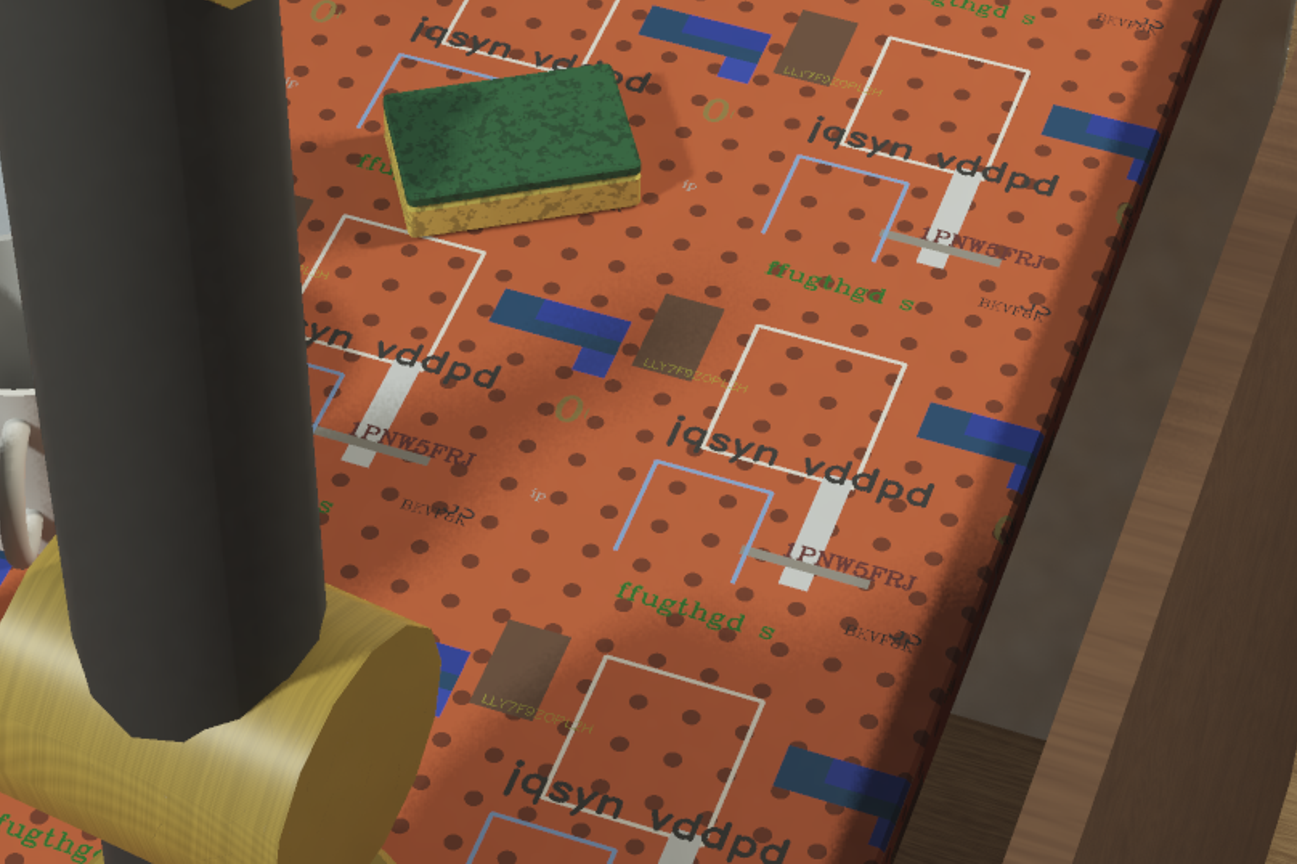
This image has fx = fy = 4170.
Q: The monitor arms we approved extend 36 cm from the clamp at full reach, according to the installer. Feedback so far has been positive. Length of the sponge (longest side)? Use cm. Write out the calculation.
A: Distance from the camera ≈ 169.3 cm
Edges: (392, 167), (631, 132)
Size in the image = √((631 - 392)² + (167 - 132)²) = 242 px
Physical size = distance from the camera · size in the image / focal length = 169.3 · 242 / 4170 = 9.8 cm
